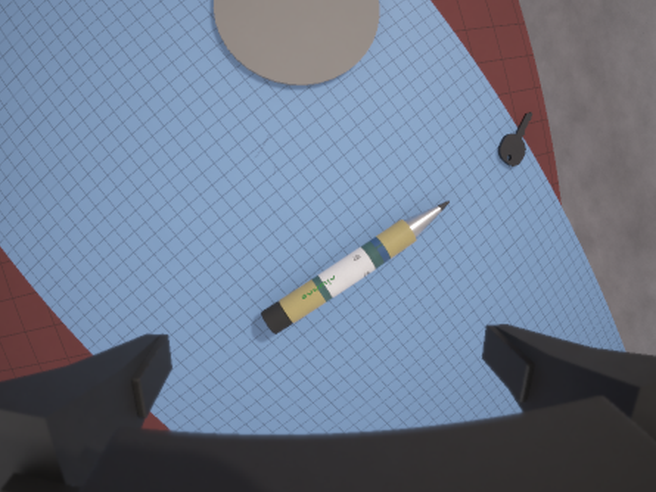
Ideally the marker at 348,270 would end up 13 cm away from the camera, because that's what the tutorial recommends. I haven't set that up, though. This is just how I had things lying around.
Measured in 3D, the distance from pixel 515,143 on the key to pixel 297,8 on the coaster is 17 cm.
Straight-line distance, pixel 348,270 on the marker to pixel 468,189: 9.9 cm.
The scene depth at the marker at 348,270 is 26.1 cm.
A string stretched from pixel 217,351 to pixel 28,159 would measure 16.8 cm.
